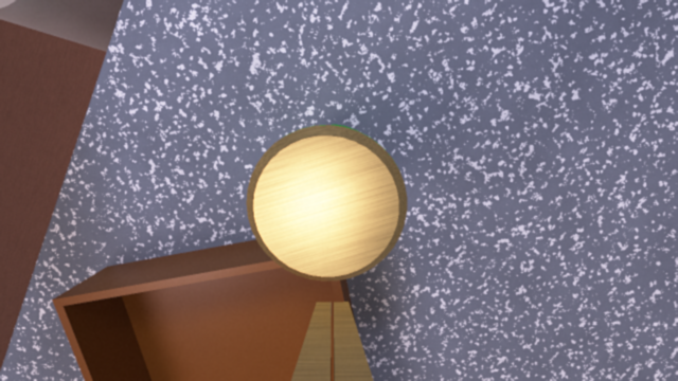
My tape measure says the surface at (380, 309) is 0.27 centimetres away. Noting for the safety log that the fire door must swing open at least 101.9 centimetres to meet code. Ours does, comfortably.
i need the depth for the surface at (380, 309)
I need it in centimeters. About 27.2 centimetres, going by the photo. Is 0.27 centimetres a typo?
